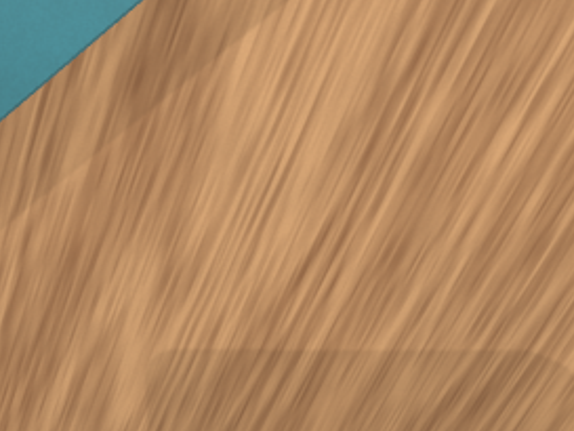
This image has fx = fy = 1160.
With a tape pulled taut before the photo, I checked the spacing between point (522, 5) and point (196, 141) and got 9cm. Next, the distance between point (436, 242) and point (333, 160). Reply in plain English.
The segment joining point (436, 242) and point (333, 160) has a length of 4.1cm.
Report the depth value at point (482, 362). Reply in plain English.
The distance from the camera to point (482, 362) is 36.2cm.
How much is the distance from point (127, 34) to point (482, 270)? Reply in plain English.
The distance from point (127, 34) to point (482, 270) is 12.4cm.
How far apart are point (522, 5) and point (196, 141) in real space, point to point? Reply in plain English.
Between point (522, 5) and point (196, 141), the distance is 9cm.
